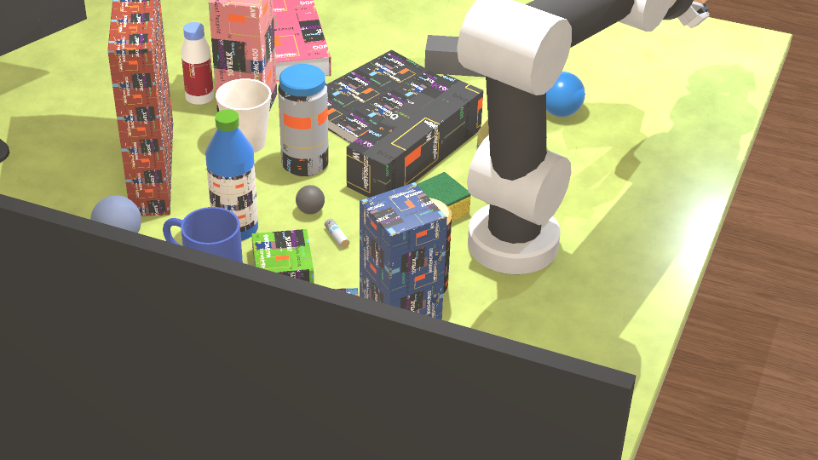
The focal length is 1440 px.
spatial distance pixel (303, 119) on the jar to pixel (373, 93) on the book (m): 0.23
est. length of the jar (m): 0.16
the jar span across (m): 0.07
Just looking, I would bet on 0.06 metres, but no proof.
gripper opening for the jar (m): 0.07
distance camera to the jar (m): 1.96
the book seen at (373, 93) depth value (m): 2.15
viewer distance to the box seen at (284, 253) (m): 1.86
